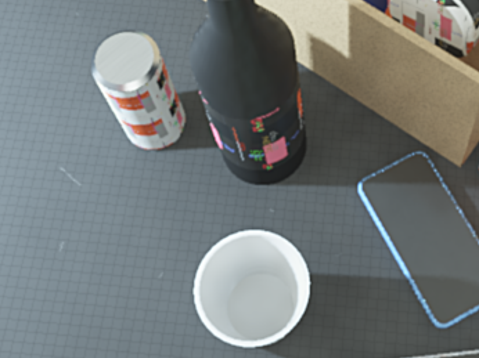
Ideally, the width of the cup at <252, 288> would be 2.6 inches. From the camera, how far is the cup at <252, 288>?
around 30.1 inches

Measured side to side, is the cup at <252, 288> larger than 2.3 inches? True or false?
true

